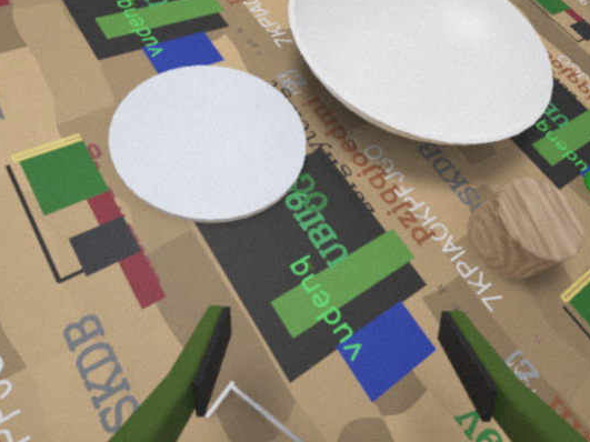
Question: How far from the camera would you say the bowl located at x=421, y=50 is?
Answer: 10.5in

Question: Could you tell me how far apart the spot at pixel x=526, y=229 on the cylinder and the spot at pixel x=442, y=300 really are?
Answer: 2.1in

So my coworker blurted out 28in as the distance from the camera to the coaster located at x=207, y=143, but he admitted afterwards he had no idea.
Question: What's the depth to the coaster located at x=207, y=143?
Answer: 8in

